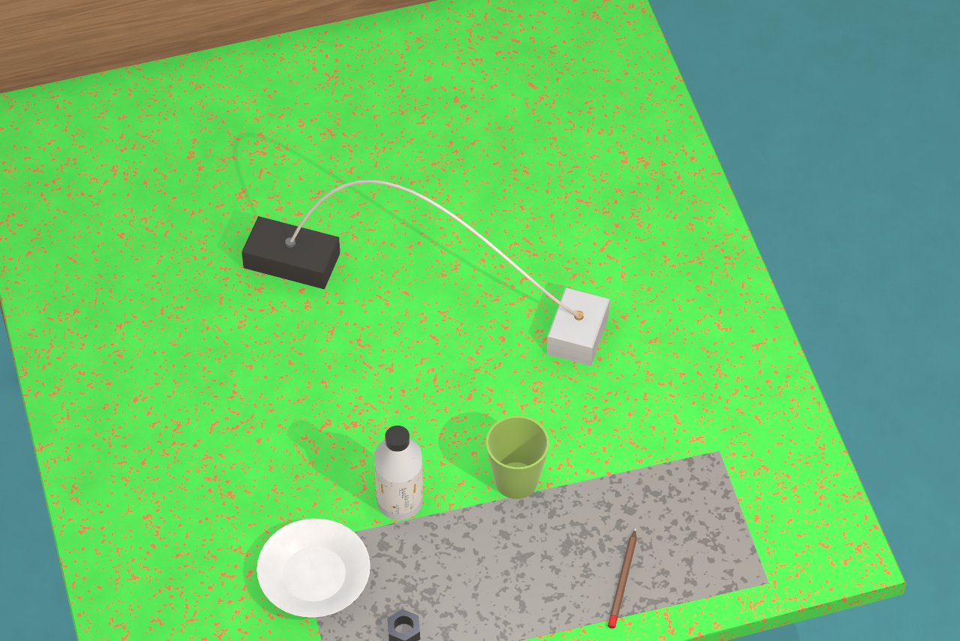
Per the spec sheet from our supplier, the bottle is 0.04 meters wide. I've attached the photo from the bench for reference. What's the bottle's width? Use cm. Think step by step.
Physical span ≈ 4.0 cm (your figure)
There's nothing to calculate: the width is 4.0 cm.
